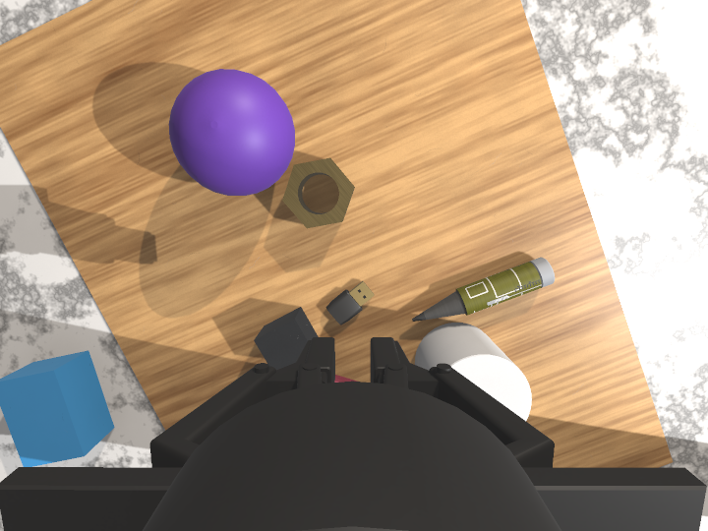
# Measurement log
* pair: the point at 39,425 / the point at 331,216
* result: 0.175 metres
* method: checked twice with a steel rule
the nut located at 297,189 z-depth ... 0.189 metres.
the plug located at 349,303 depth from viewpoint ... 0.207 metres.
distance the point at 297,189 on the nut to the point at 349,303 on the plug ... 0.062 metres.
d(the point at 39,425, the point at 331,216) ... 0.175 metres.
